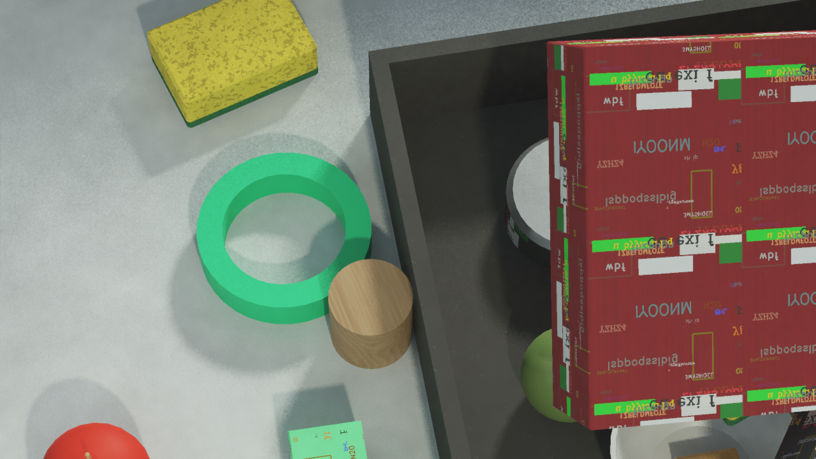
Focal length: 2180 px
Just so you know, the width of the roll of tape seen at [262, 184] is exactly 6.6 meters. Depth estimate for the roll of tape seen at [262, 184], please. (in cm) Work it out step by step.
6.6 meters can't be right, so I'll go by the picture.
True size ≈ 9.8 cm
Edges: (214, 184), (335, 276)
Size in pixels = √((335 − 214)² + (276 − 184)²) = 152 px
Depth = focal length × true size / size in pixels = 2180 × 9.8 / 152 = 140.6 cm
